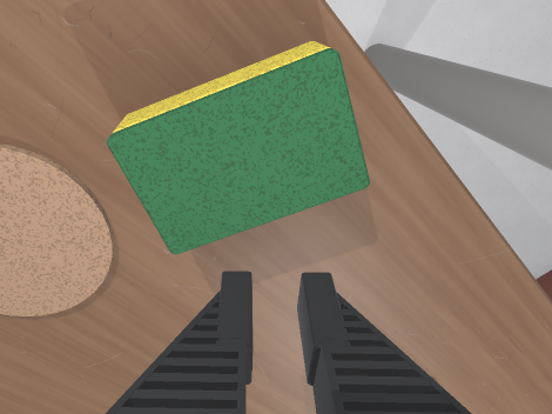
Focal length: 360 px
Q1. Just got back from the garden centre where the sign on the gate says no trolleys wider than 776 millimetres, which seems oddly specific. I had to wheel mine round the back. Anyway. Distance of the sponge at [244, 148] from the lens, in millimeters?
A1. 137

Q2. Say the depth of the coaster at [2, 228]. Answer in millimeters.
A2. 170

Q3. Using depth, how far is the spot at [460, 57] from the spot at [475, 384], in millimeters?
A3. 944

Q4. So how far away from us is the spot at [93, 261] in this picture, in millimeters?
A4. 187

